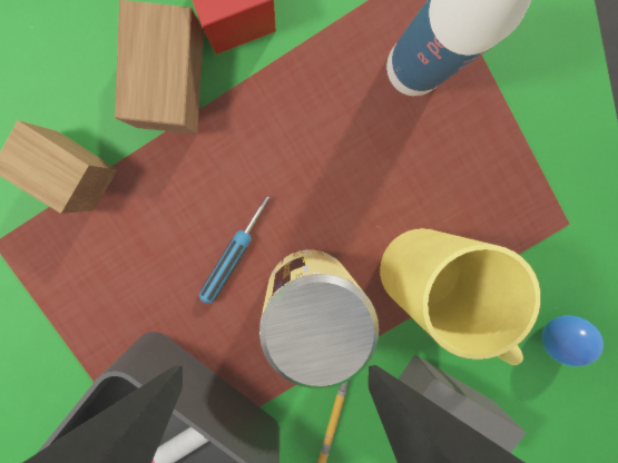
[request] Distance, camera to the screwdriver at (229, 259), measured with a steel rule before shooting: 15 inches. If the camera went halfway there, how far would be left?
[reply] 7.5 inches
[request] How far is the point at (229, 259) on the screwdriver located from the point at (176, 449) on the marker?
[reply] 8.4 inches
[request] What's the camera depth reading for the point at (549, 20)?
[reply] 15.7 inches
